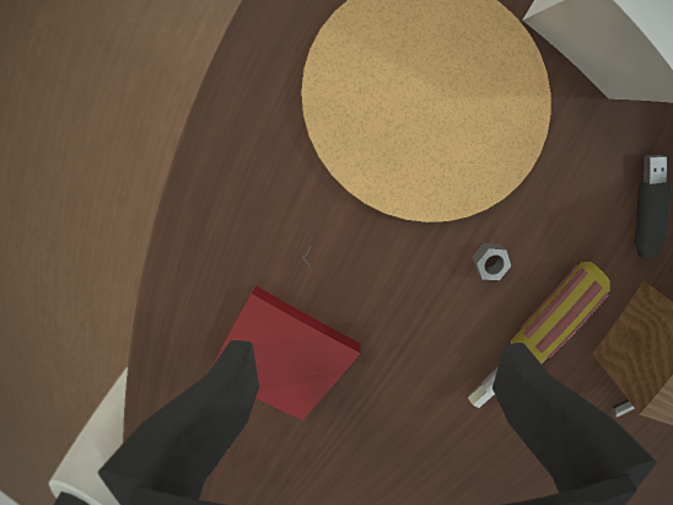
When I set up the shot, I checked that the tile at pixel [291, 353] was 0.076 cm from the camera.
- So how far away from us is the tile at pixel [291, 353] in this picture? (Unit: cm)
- I think there's been a mix-up: it looks like 14.6 cm, not 0.076 cm.
